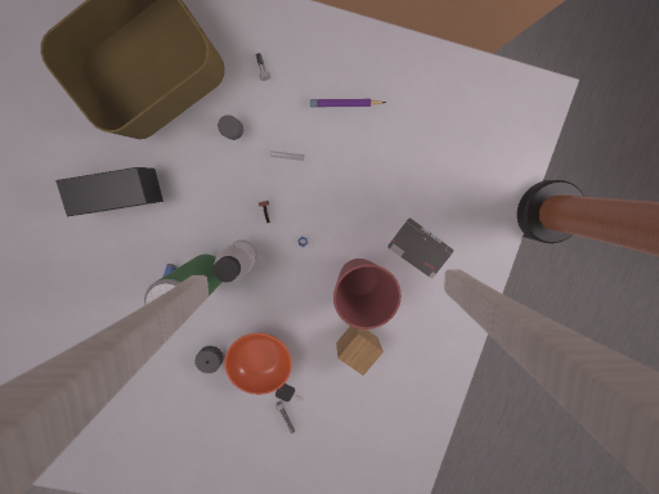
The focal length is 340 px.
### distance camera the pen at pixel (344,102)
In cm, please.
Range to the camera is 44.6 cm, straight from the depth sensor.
According to the information above, 44.6 cm.

